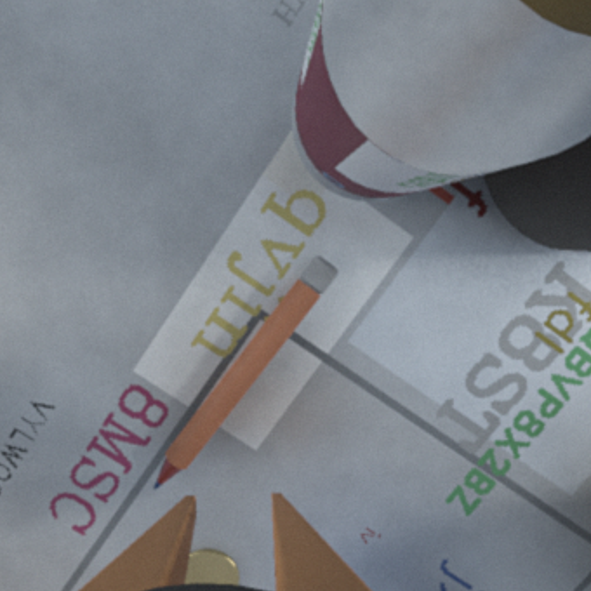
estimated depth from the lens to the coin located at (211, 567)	16.7 centimeters
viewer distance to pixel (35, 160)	15 centimeters
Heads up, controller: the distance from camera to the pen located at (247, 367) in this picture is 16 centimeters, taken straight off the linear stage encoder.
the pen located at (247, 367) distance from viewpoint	16 centimeters
